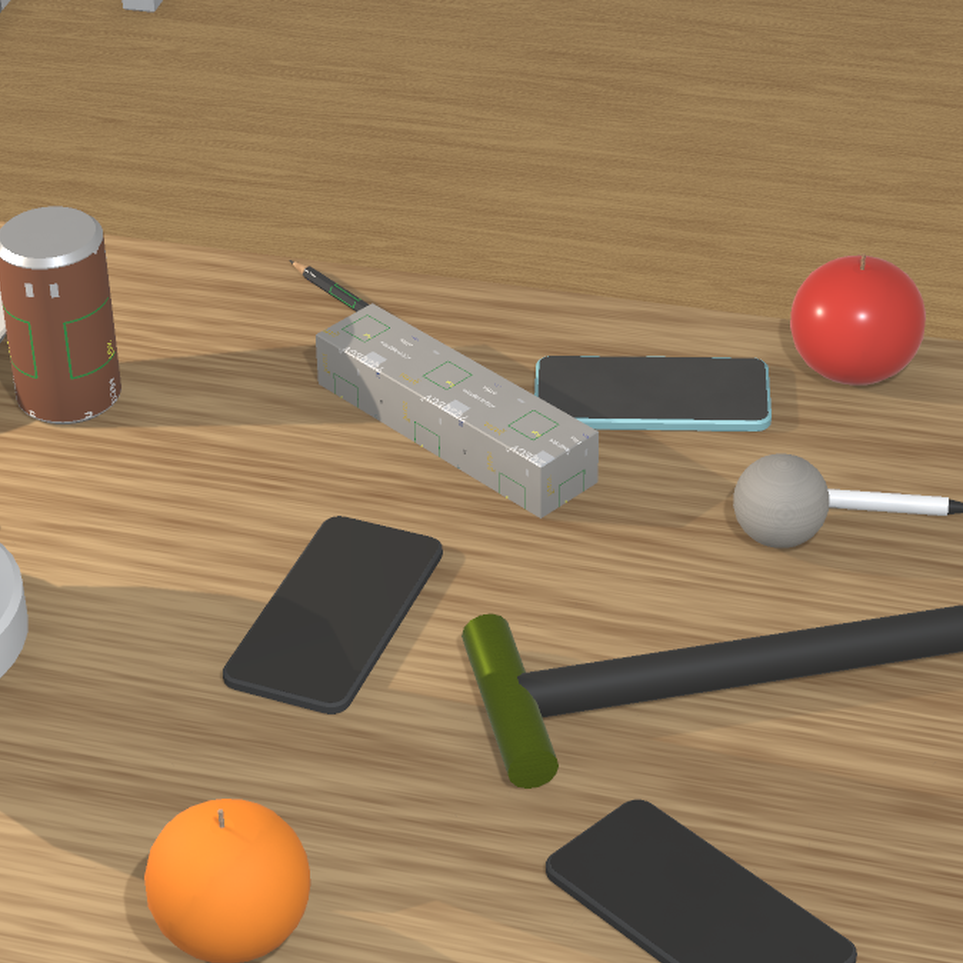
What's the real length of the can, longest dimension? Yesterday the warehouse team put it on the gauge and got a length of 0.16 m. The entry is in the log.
0.16 m
